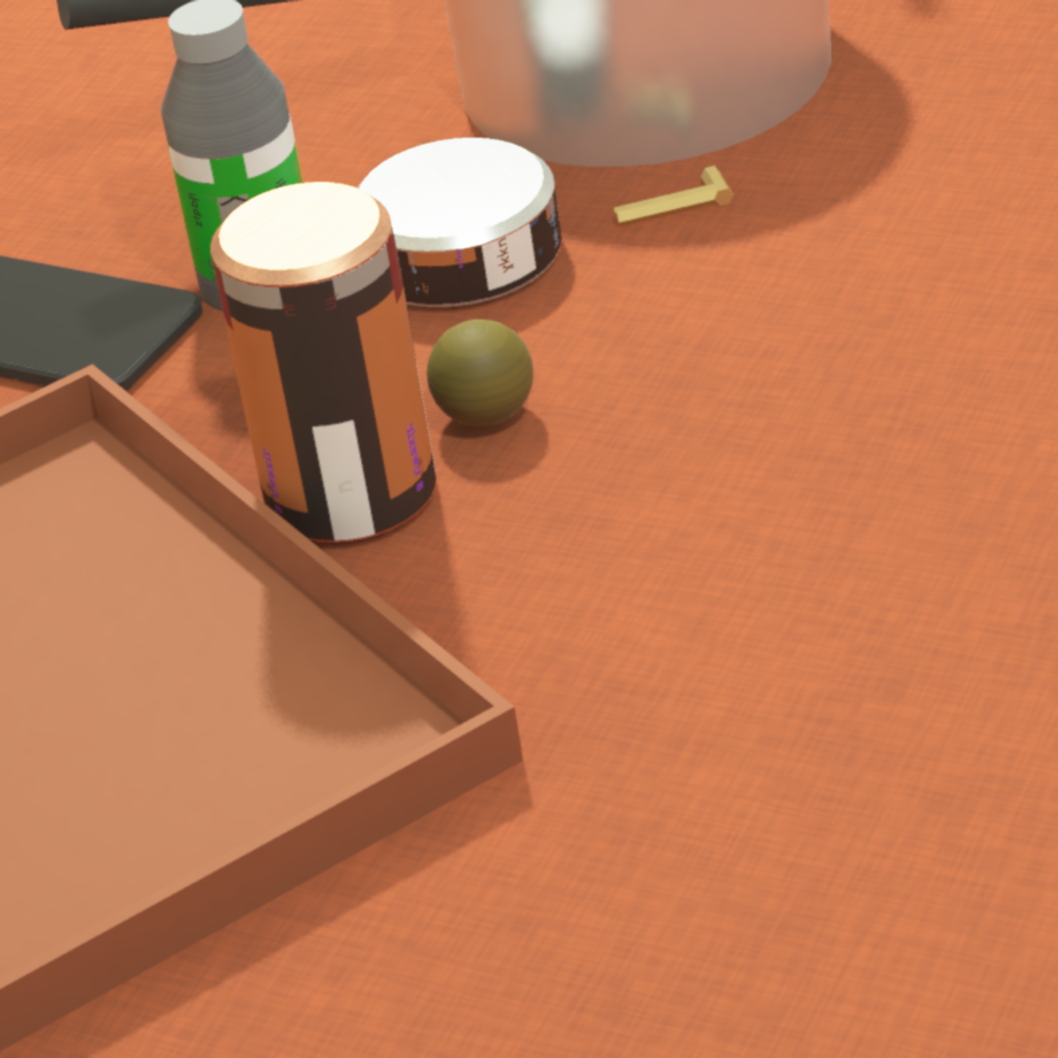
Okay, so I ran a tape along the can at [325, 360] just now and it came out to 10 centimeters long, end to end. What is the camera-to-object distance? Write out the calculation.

True size ≈ 10.0 cm (as stated)
Edges: (292, 185), (355, 541)
Size in pixels = √((355 - 292)² + (541 - 185)²) = 362 px
Focal length ≈ 3380 px
Distance = focal length · true size / size in pixels = 3380 · 10.0 / 362 = 93.4 cm
